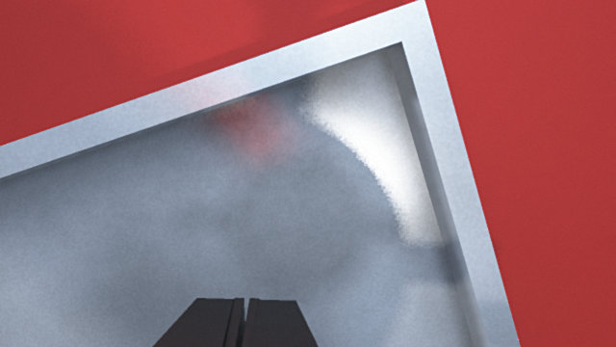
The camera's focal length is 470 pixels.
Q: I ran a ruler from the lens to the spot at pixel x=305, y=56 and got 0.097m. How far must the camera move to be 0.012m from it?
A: 0.085m
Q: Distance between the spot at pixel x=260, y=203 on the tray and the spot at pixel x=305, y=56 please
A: about 0.047m
